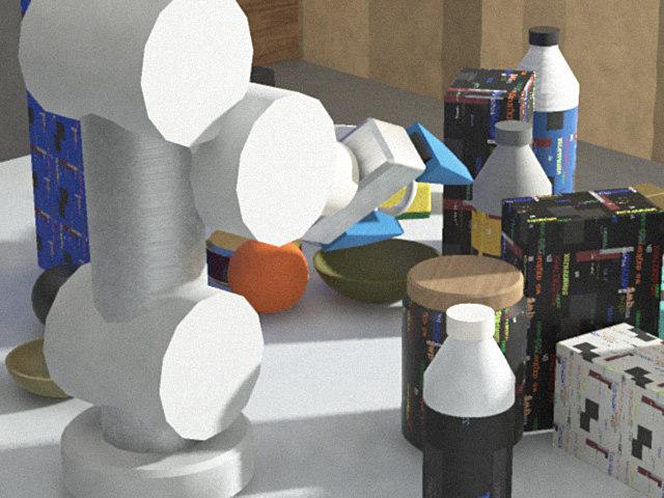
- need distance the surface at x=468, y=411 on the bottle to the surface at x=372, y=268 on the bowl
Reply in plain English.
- 48.3 cm or so.
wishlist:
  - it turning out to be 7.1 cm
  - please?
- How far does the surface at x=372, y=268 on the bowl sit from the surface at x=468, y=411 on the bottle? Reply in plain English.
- 48.3 cm or so.
